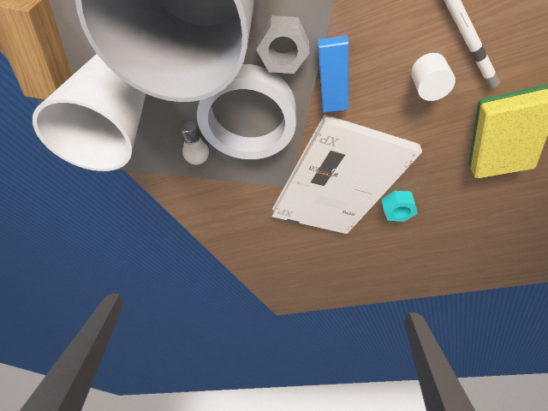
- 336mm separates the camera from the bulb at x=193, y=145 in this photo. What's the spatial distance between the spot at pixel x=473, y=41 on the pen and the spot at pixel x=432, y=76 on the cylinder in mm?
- The 3D distance between the spot at pixel x=473, y=41 on the pen and the spot at pixel x=432, y=76 on the cylinder comes to 38mm.
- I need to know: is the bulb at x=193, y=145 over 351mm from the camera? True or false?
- false
